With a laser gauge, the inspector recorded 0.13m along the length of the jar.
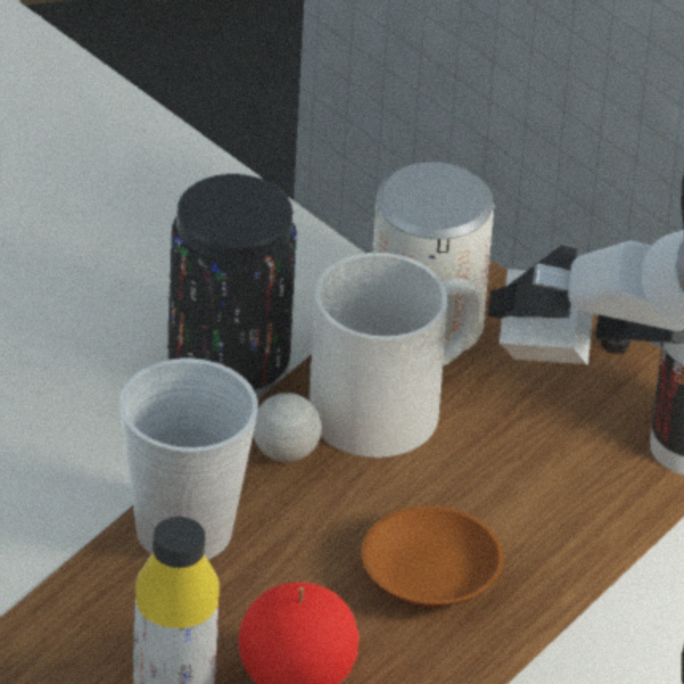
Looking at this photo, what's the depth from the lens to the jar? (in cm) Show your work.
Actual span ≈ 13.0 cm (your figure)
Opposite edges: (227, 366), (237, 174)
Span in the image = √((237 − 227)² + (366 − 174)²) = 192 px
Focal length ≈ 5470 px
Distance from the camera = focal length × actual span ÷ span in the image = 5470 × 13.0 ÷ 192 = 370.4 cm
